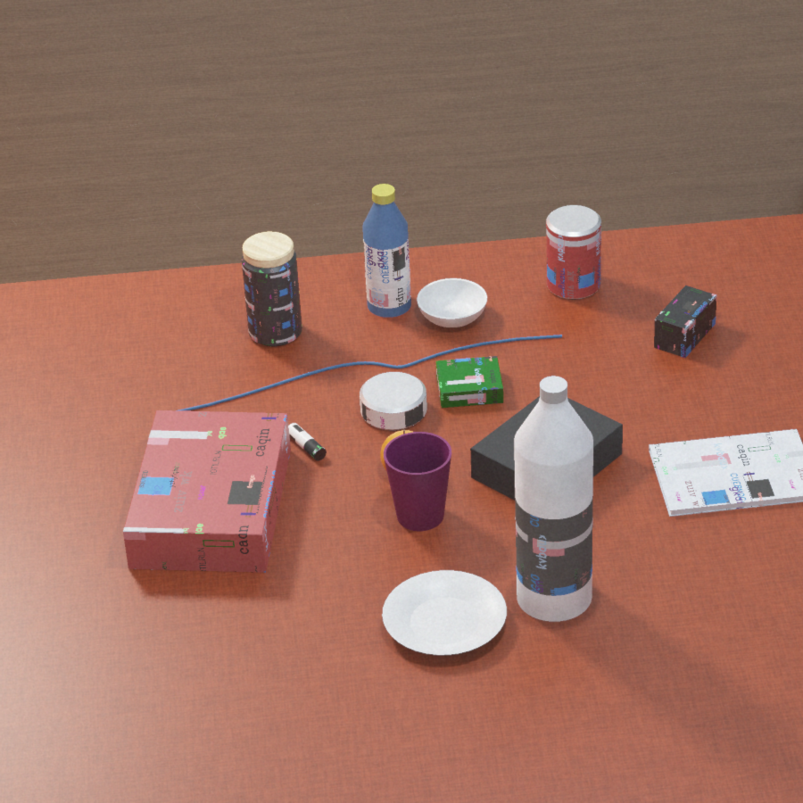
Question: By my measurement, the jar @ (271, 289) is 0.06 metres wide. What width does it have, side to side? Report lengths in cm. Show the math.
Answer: Physical span ≈ 6.0 cm (given)
So the width is 6.0 cm.
